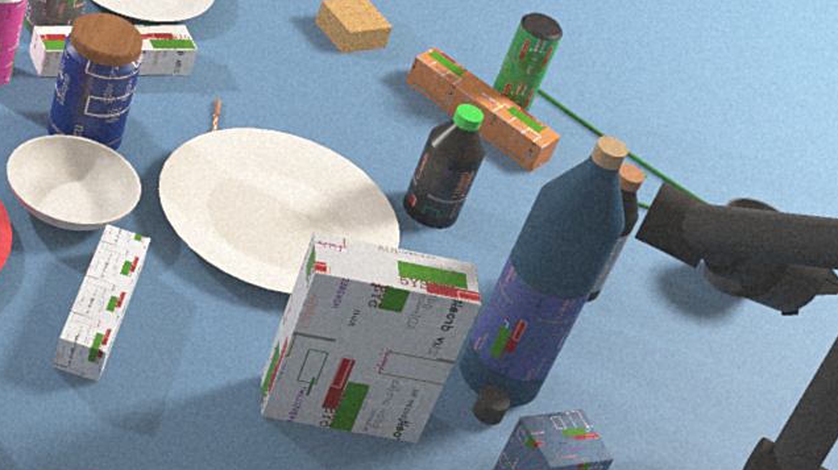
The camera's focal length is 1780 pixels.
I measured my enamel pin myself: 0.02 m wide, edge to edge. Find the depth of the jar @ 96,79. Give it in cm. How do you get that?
True size: about 8.0 cm
Opposite edges: (60, 69), (135, 88)
Size in pixels = sqrt((135 - 60)^2 + (88 - 69)^2) = 77 px
Depth = focal length * true size / size in pixels = 1780 * 8.0 / 77 = 184.9 cm
